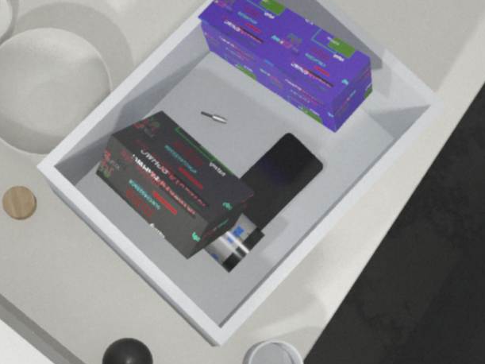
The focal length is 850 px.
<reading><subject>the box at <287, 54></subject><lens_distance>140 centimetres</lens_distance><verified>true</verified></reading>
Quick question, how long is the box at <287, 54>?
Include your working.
Distance = 140.0 cm, as given
Opposite edges: (211, 2), (362, 101)
Apparent size = sqrt((362 - 211)^2 + (101 - 2)^2) = 181 px
Actual size = distance * apparent size / focal length = 140.0 * 181 / 850 = 29.8 cm
